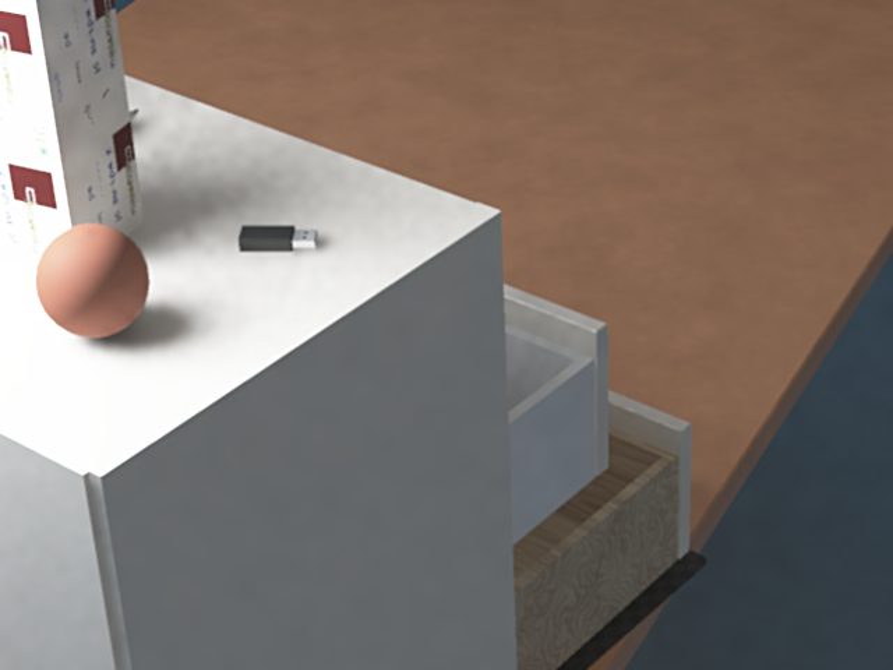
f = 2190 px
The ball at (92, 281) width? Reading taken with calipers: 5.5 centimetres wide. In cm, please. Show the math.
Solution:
Real size ≈ 5.5 cm (as stated)
There's nothing to calculate: the width is 5.5 cm.
